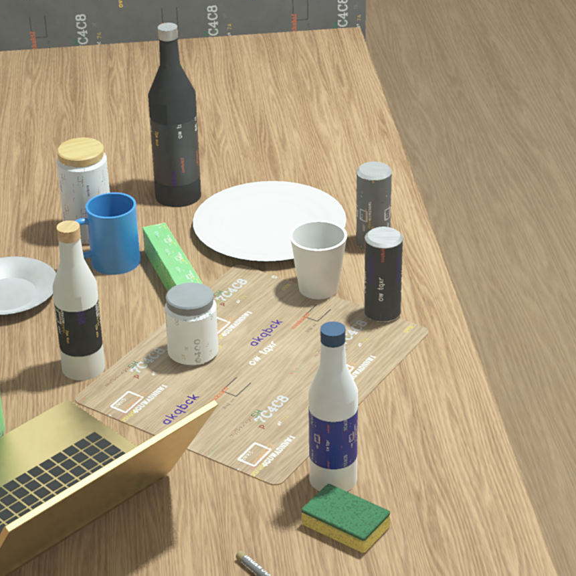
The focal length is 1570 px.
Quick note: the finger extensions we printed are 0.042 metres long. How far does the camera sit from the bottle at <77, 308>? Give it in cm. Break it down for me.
Actual span ≈ 5.8 cm
Edge pixels: (54, 302), (97, 298)
Span in pixels = √((97 − 54)² + (302 − 298)²) = 43 px
Depth = focal length × actual span / span in pixels = 1570 × 5.8 / 43 = 211.8 cm
